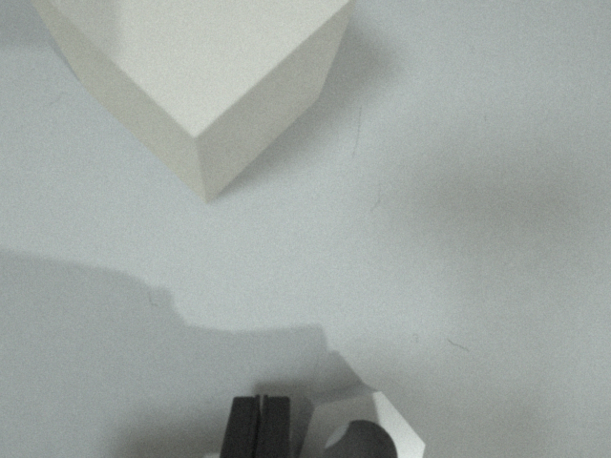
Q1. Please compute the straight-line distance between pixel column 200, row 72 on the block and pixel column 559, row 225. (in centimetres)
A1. 13.5

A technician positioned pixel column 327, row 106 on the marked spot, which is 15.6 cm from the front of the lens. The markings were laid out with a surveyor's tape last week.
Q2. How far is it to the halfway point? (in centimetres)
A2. 7.8

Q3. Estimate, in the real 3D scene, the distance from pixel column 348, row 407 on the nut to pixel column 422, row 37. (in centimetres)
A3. 13.2

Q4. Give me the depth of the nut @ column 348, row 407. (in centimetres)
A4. 12.1

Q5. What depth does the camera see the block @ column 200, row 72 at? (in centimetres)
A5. 9.4

